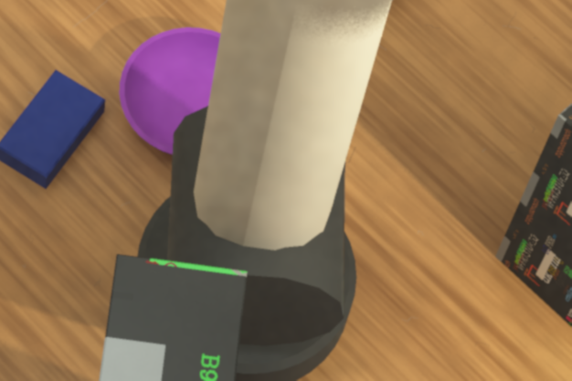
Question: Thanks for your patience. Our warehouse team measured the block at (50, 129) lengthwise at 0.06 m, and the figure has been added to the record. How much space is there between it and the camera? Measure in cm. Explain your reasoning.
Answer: Actual size = 6.0 cm (from the question)
Endpoints: (18, 171), (82, 86)
Apparent size = sqrt((82 - 18)^2 + (171 - 86)^2) = 106 px
Focal length ≈ 2360 px
Distance from the camera = focal length * actual size / apparent size = 2360 * 6.0 / 106 = 133.6 cm
